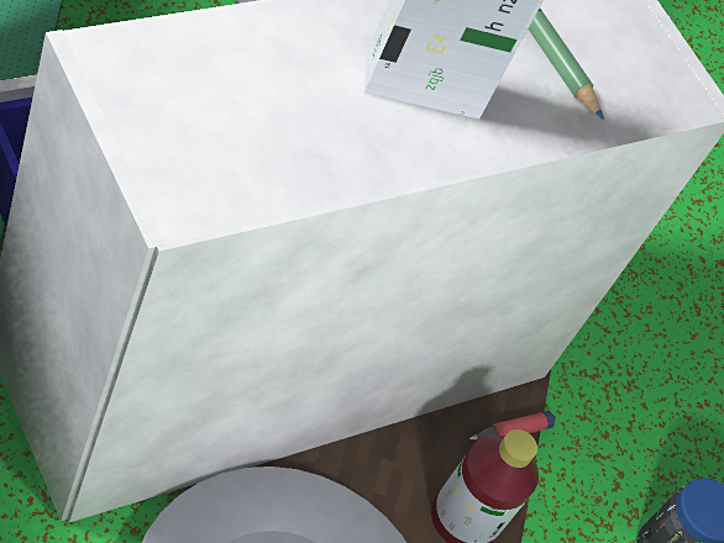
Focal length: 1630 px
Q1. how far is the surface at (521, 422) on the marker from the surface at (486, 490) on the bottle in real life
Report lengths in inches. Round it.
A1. Straight line: 7 inches.

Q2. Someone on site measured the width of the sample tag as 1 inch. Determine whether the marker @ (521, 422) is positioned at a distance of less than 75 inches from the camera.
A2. Yes.

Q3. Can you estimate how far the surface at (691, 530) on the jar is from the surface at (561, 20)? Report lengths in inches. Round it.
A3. My estimate is 19 inches.

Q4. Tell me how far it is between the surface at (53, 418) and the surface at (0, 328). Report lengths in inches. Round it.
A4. Looks like 5 inches.

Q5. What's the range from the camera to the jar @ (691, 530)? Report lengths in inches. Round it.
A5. Looks like 57 inches.

